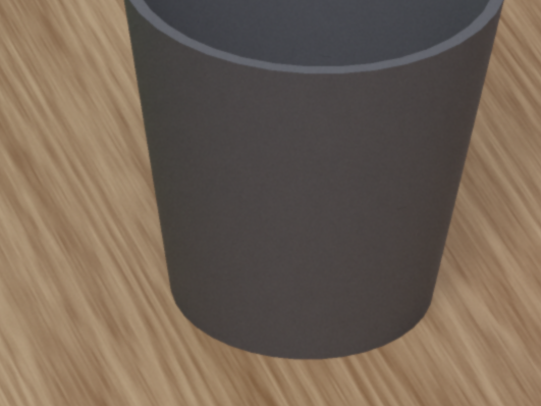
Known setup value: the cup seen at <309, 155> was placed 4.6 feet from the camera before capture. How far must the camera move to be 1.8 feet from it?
2.8 feet.
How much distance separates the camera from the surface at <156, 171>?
Roughly 4.7 feet.
